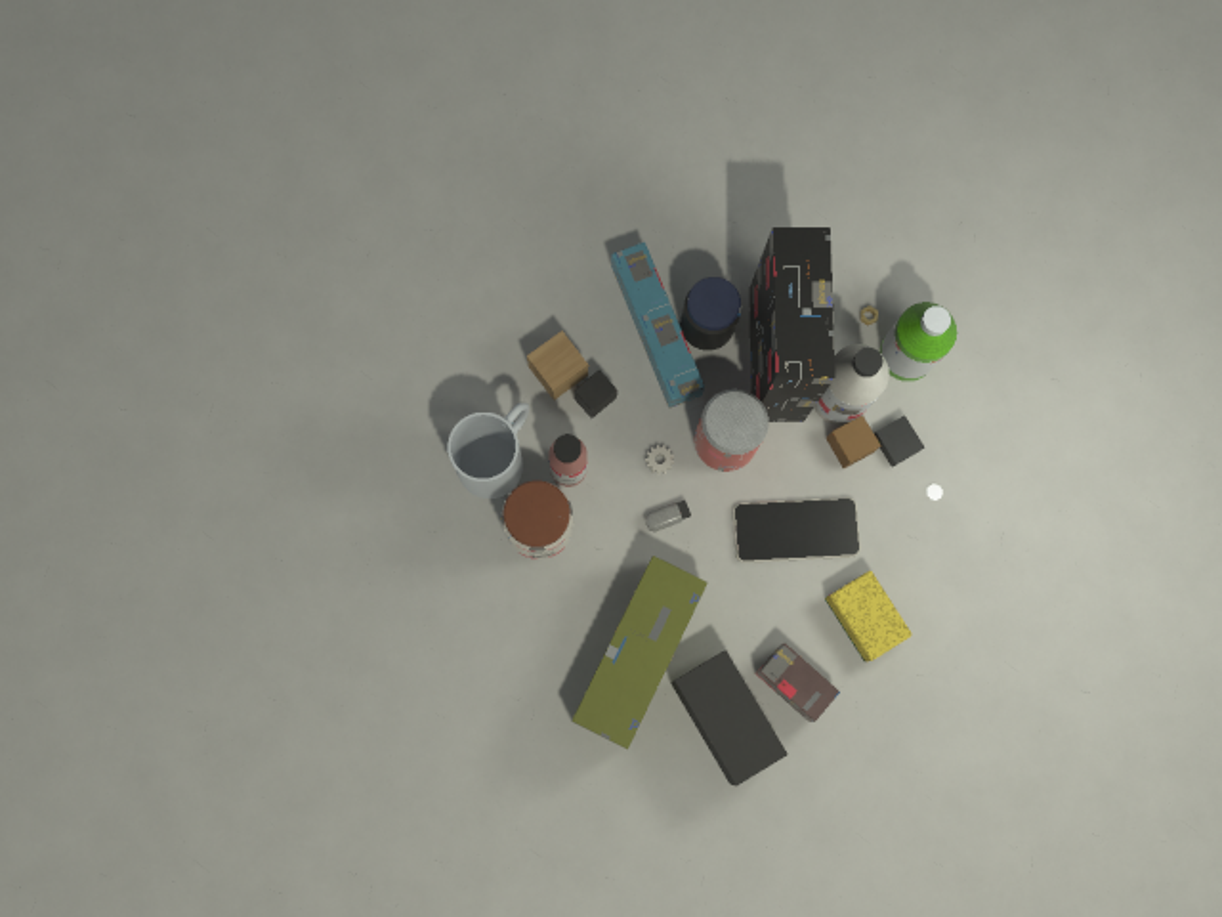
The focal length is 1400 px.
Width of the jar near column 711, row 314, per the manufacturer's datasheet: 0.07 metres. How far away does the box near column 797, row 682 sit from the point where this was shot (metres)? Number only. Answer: 1.74
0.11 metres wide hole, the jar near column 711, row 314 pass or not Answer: yes
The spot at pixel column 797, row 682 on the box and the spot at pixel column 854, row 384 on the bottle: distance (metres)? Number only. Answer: 0.38
